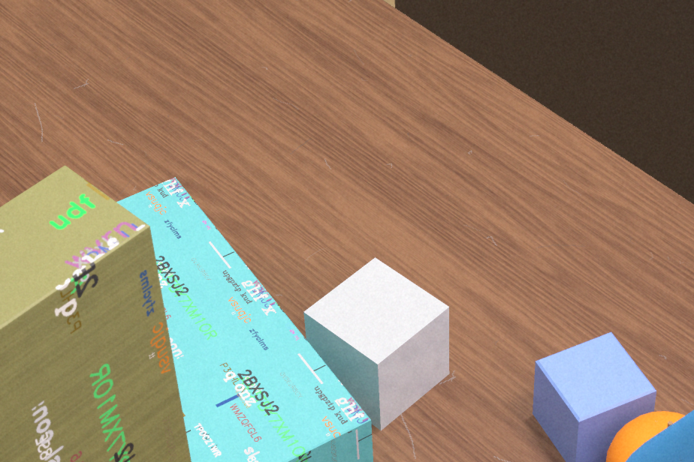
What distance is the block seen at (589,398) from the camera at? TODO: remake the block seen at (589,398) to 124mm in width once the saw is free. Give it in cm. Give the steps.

Actual size ≈ 6.3 cm
Edges: (544, 429), (636, 365)
Size in pixels = √((636 - 544)² + (429 - 365)²) = 112 px
Focal length ≈ 1760 px
Distance = focal length · actual size / size in pixels = 1760 · 6.3 / 112 = 99.0 cm
